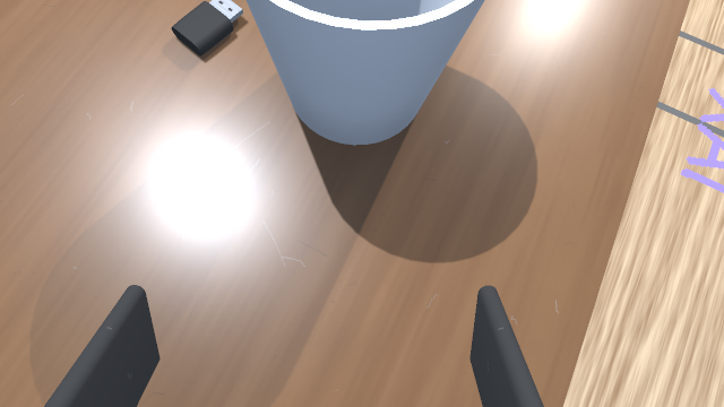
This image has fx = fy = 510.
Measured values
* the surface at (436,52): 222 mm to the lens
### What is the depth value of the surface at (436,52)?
222 mm

